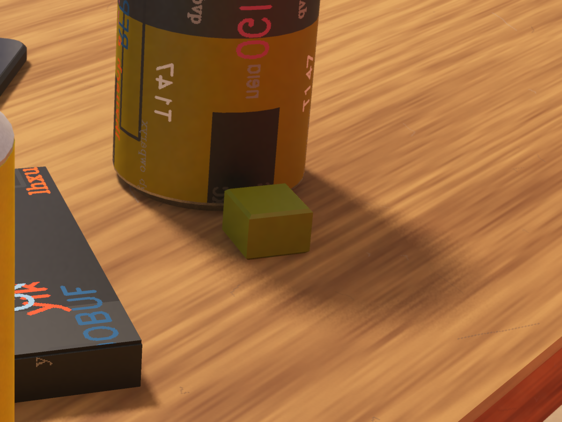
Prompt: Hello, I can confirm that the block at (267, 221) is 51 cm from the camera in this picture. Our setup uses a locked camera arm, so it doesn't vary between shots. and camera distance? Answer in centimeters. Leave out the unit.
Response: 51

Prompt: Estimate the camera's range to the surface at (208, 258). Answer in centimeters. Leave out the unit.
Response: 51.4

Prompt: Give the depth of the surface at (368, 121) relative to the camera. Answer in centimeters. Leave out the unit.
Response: 64.1

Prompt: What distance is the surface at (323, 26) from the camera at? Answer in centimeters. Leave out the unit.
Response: 75.4

